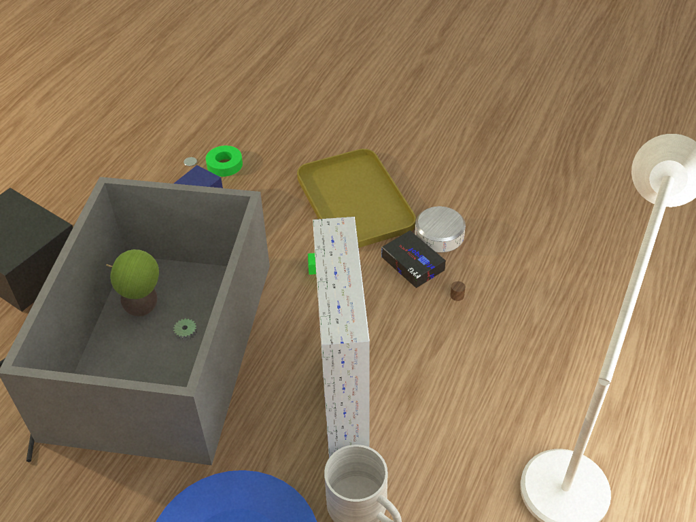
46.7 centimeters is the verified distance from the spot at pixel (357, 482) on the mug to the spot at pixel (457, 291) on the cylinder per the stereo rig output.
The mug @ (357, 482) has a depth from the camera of 150.9 centimeters.
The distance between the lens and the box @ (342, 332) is 125.7 centimeters.
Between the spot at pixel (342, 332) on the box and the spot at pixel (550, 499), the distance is 50.5 centimeters.
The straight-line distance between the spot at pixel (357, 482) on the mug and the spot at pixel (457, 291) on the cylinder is 46.7 centimeters.
